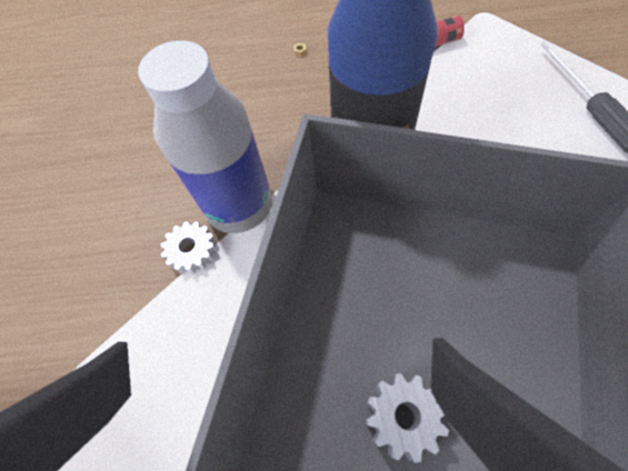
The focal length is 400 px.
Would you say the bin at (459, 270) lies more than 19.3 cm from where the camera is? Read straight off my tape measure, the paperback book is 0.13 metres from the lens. yes
